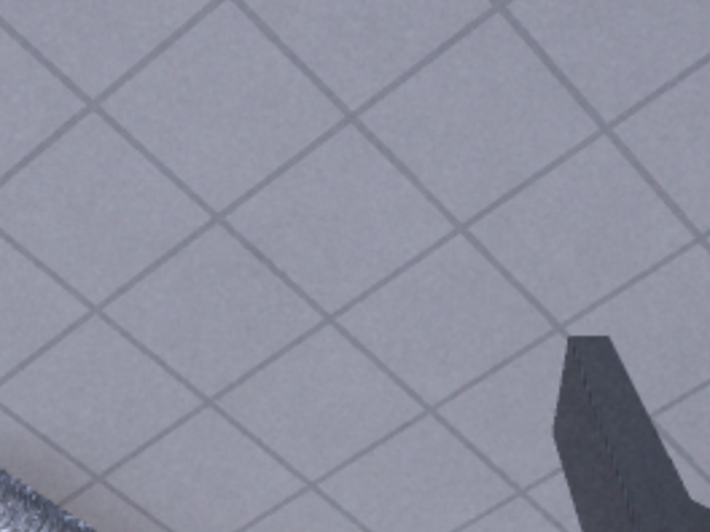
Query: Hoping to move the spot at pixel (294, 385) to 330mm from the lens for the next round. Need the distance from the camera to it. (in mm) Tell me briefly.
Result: Somewhere near 271mm.
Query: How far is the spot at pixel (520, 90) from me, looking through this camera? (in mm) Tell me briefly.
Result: It's 231mm away.
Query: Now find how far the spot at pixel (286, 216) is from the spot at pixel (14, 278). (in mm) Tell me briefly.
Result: About 57mm.
